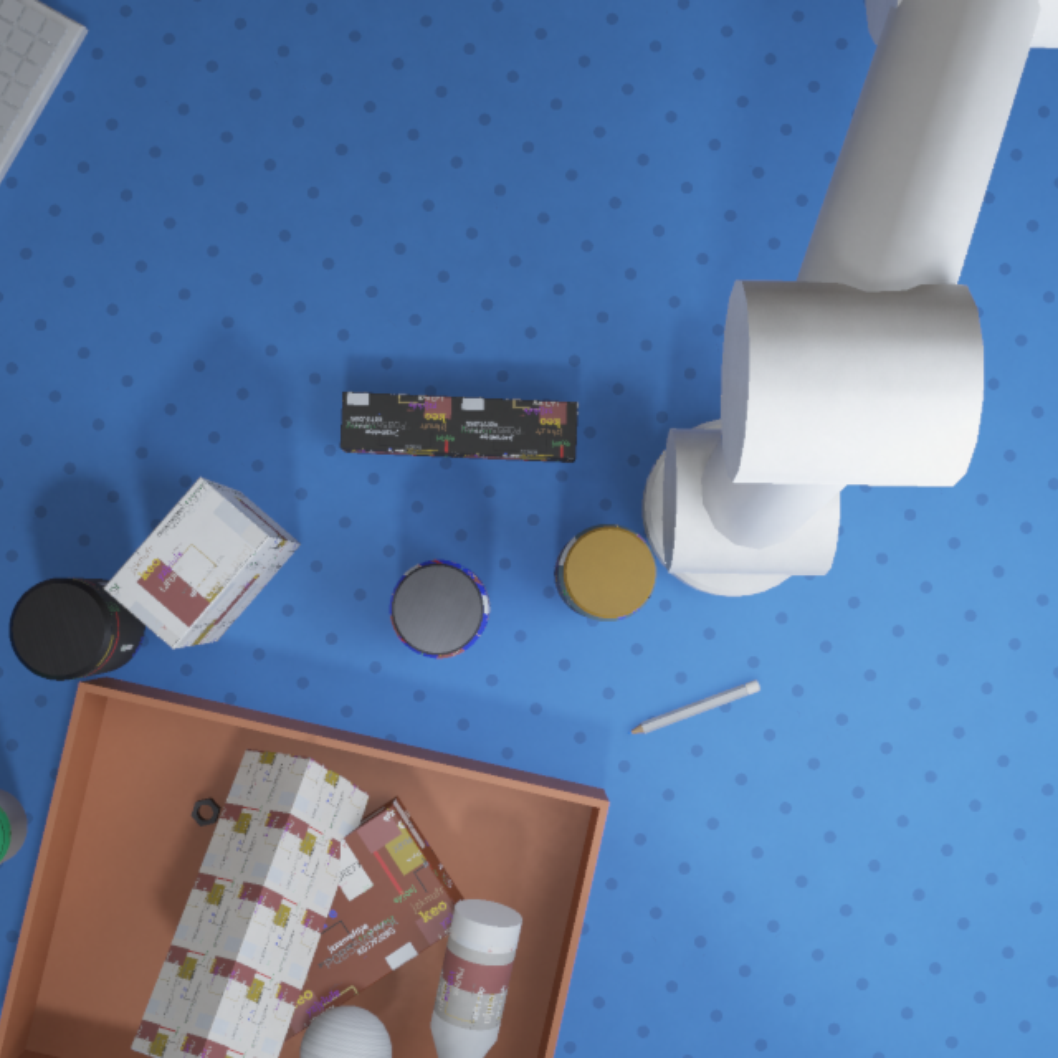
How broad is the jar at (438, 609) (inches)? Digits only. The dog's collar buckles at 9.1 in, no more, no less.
2.7
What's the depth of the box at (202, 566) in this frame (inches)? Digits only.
42
